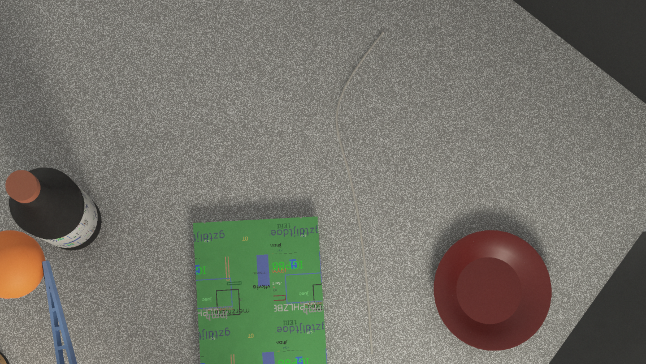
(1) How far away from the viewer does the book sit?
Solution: 113.6 cm
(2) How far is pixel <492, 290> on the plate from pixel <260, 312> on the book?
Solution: 31.2 cm
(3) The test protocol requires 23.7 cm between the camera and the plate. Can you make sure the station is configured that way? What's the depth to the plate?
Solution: 117.6 cm
